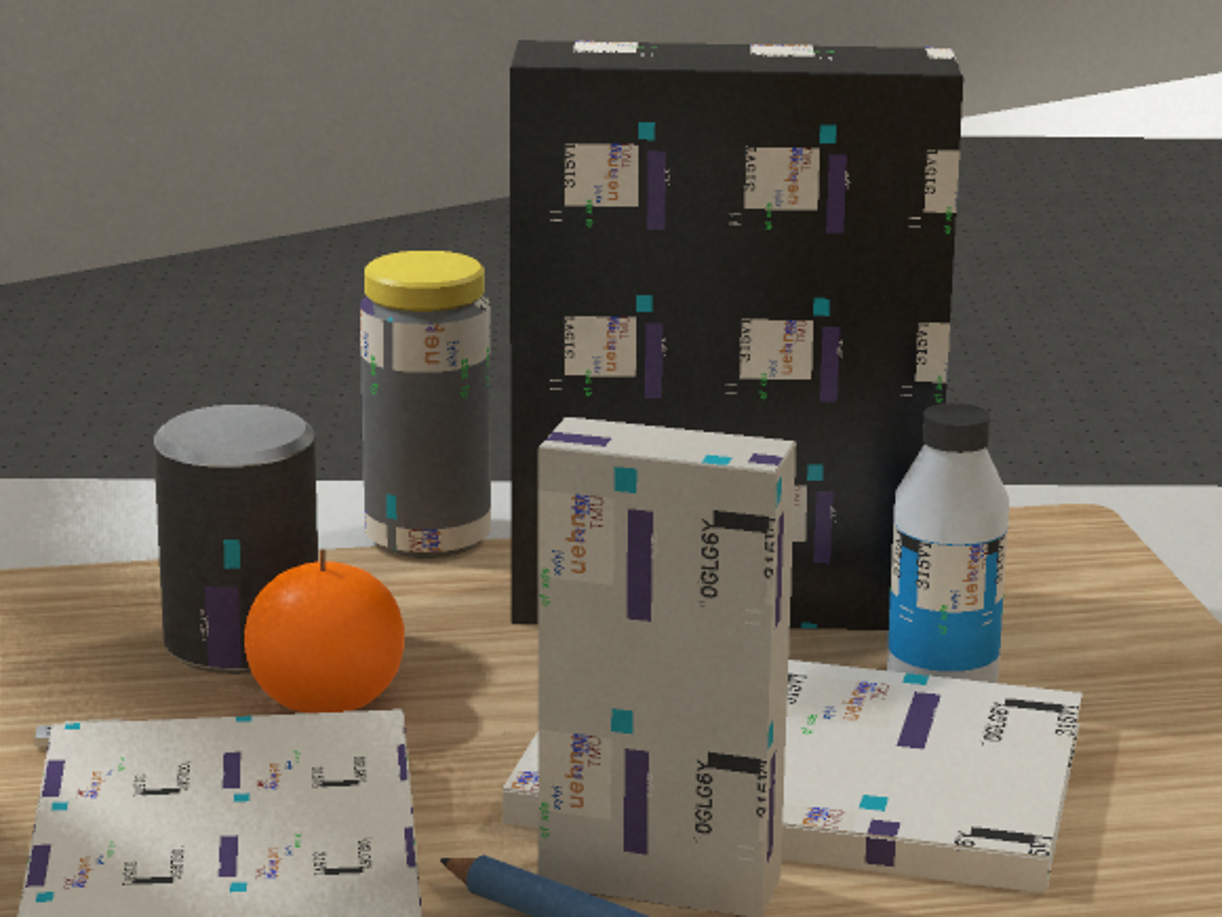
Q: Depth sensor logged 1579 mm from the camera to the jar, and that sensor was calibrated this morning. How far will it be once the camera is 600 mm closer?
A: 979 mm.
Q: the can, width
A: 84 mm.
